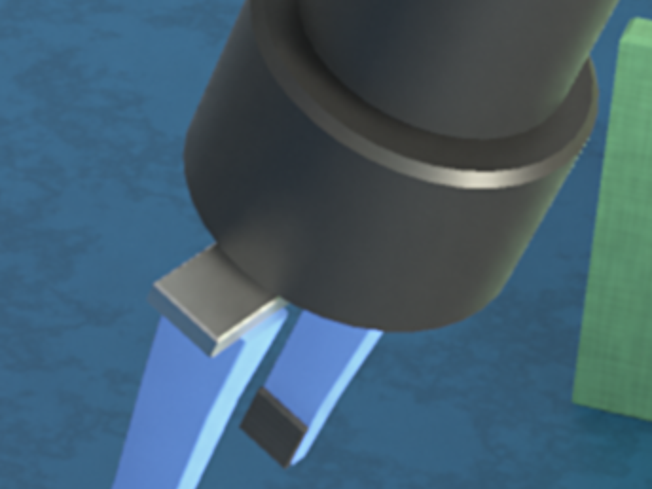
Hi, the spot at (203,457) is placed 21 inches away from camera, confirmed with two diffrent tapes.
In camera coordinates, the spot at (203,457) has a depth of 21 inches.
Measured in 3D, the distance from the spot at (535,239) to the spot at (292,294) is 56.4 inches.
